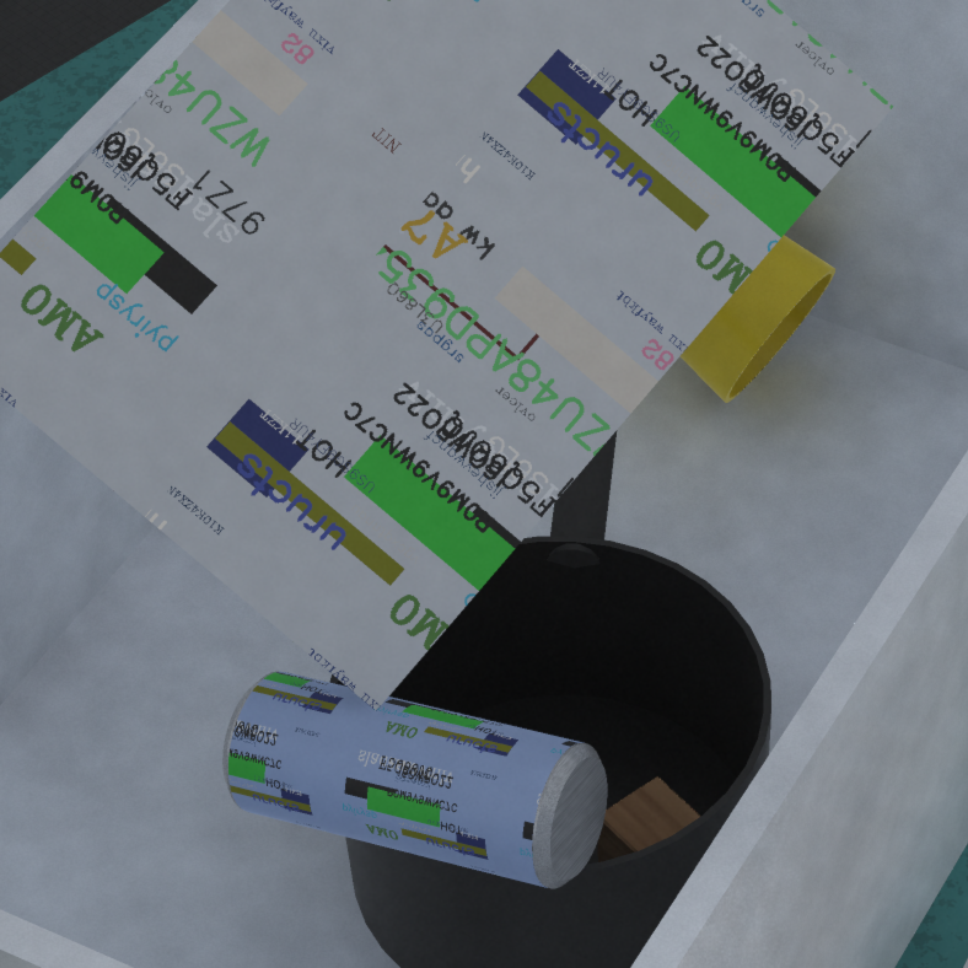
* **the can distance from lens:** 1.26 meters
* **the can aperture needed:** 0.05 meters
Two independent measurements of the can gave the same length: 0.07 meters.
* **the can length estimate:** 0.07 meters
